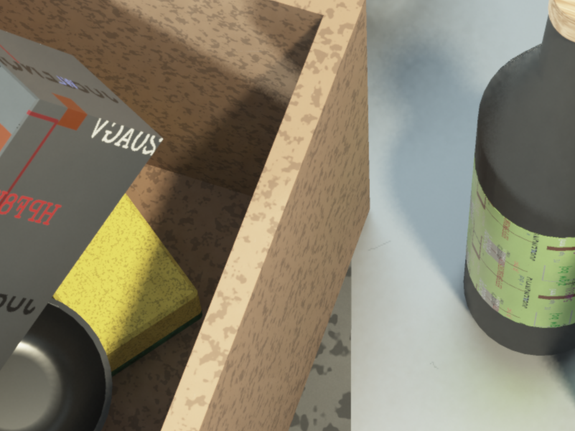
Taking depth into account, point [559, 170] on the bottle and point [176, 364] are 26.6 centimetres apart.
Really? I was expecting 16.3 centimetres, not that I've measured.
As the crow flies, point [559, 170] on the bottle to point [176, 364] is 26.6 centimetres.
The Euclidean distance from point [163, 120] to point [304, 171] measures 18.7 centimetres.
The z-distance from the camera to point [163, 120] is 104.7 centimetres.
